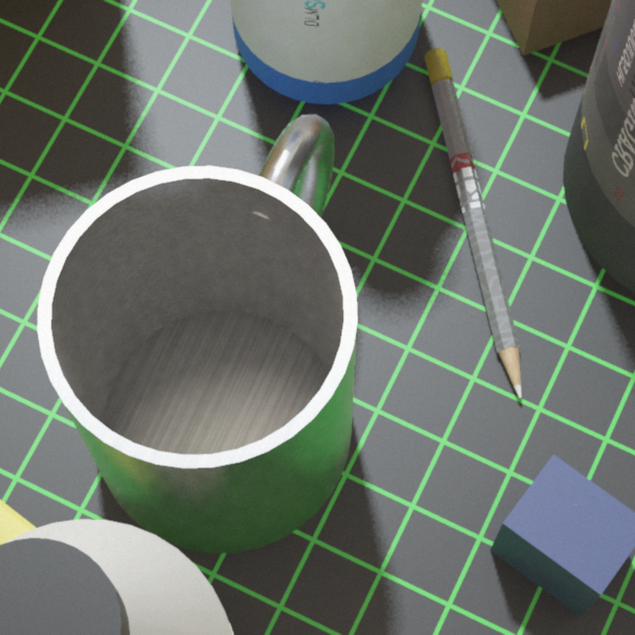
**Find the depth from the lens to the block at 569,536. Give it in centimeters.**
45 centimetres

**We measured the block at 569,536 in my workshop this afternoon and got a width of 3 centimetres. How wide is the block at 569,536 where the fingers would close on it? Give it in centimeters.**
3 centimetres

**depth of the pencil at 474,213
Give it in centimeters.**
48 centimetres

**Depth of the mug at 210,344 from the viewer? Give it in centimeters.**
47 centimetres

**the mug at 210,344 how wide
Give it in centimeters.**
7 centimetres

